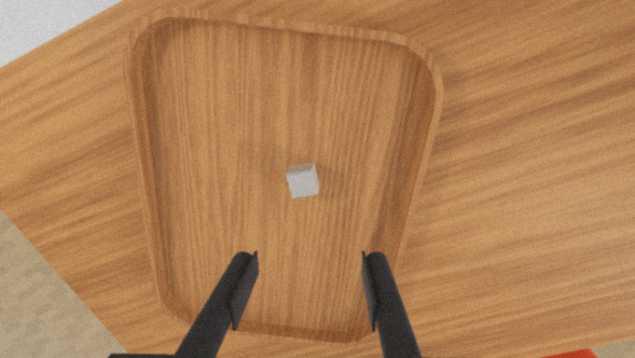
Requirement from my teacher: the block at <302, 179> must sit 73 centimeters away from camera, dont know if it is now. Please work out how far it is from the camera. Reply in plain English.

The camera is 21.1 centimeters from the block at <302, 179>.

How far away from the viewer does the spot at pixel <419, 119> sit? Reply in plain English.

About 21 centimeters.

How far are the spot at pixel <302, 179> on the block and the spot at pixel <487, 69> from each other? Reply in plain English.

Roughly 15 centimeters.

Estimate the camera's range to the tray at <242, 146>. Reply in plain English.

Roughly 22.6 centimeters.

